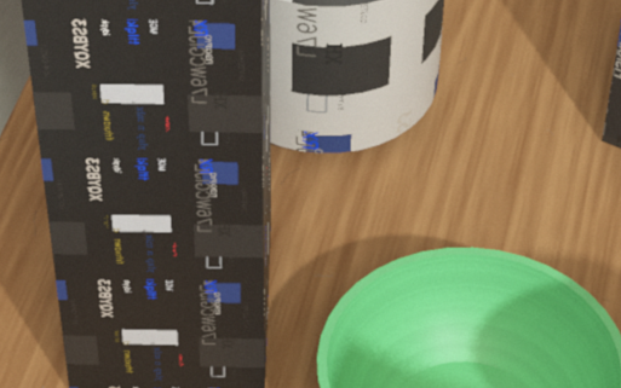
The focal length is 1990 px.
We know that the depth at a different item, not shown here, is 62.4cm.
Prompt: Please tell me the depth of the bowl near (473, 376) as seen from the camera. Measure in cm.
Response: 66.2

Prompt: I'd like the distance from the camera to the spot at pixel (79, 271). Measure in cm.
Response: 61.5

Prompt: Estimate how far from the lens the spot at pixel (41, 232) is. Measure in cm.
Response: 70.9

